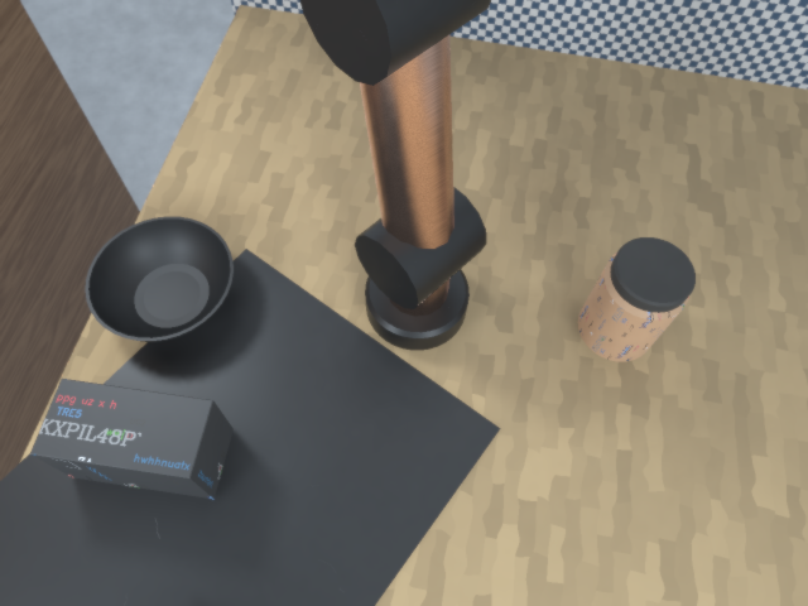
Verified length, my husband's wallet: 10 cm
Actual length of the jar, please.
11.9 cm
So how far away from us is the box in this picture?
48.8 cm
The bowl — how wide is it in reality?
13.4 cm
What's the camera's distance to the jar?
51.5 cm
